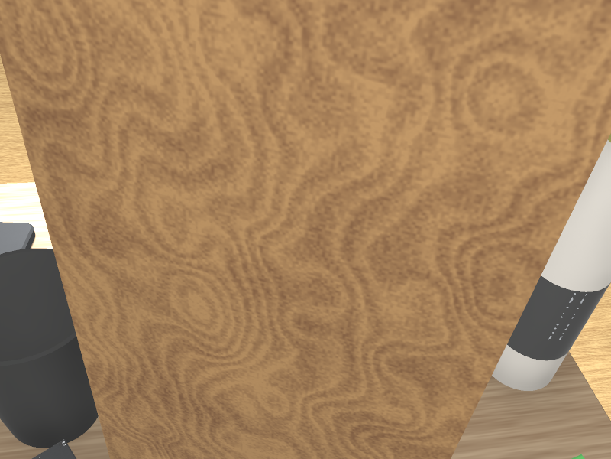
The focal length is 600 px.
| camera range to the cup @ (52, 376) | 34.6 cm |
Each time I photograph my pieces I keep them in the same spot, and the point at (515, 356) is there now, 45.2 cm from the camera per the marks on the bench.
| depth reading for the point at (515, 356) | 45.2 cm |
